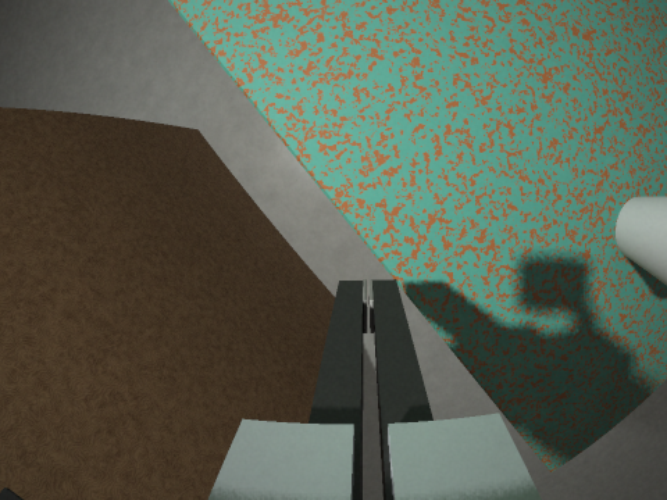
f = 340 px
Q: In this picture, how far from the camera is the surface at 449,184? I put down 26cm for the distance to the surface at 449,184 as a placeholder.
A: 19.6cm.
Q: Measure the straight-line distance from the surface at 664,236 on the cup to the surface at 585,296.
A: 8.6cm.
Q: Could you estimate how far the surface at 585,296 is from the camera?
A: 20.6cm.
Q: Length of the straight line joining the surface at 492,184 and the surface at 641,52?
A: 18.6cm.
